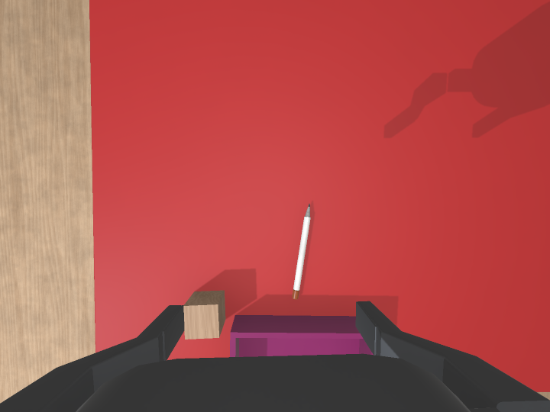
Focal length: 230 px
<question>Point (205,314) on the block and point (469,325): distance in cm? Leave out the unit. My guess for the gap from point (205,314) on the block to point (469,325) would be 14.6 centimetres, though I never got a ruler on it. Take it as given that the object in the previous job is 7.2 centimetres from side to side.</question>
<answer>30.9</answer>
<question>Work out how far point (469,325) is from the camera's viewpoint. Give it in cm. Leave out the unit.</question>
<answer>27.6</answer>
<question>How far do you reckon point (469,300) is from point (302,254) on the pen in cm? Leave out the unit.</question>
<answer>21.1</answer>
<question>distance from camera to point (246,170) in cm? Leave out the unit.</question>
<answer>25.9</answer>
